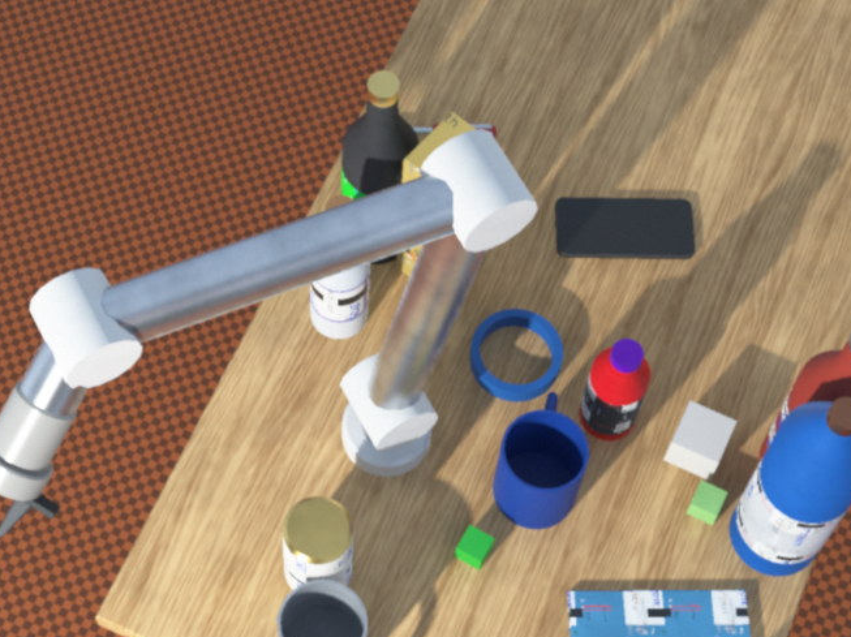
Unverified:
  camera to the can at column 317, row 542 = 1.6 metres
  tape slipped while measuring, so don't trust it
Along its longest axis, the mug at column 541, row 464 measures 0.13 metres.
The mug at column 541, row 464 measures 0.08 metres across.
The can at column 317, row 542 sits 1.84 metres from the camera.
